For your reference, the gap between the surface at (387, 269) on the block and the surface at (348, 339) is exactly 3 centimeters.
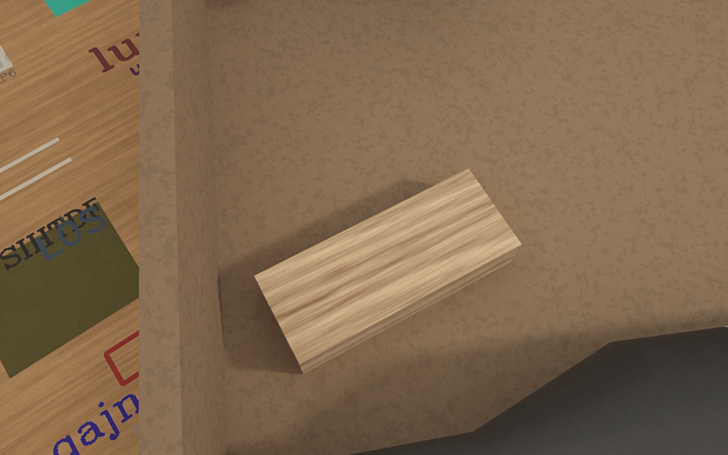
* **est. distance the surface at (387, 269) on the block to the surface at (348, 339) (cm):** 3
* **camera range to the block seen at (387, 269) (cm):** 25
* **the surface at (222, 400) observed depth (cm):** 24
